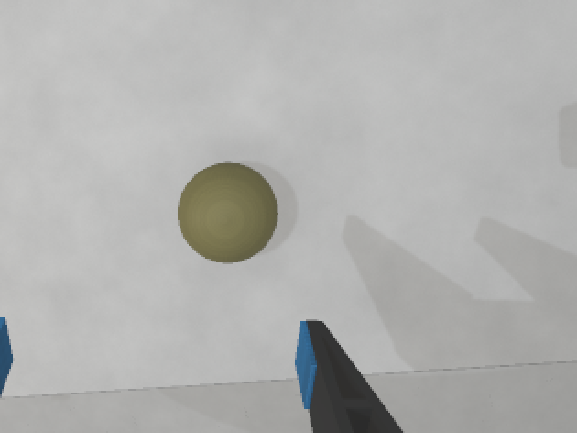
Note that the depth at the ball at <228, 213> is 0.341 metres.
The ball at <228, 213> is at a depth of 0.341 metres.
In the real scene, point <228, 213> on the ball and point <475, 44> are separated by 0.172 metres, point to point.
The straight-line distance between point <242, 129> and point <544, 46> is 0.172 metres.
